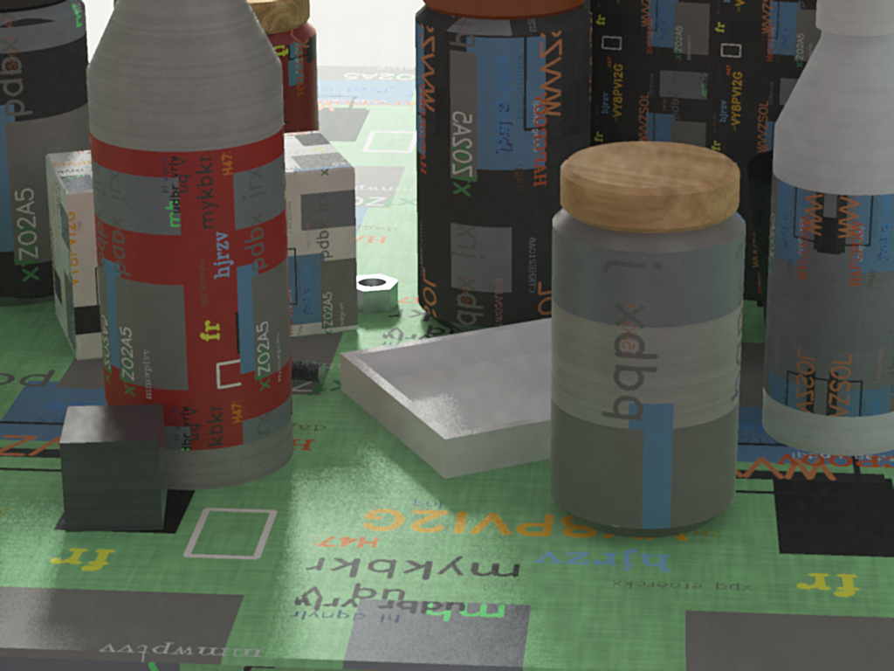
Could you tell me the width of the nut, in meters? approximately 0.018m
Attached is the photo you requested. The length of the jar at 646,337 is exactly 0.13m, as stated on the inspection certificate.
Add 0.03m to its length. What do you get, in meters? 0.16m
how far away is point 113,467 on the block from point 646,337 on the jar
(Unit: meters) approximately 0.181m
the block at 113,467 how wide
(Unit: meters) approximately 0.034m
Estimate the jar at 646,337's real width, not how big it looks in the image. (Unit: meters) approximately 0.062m
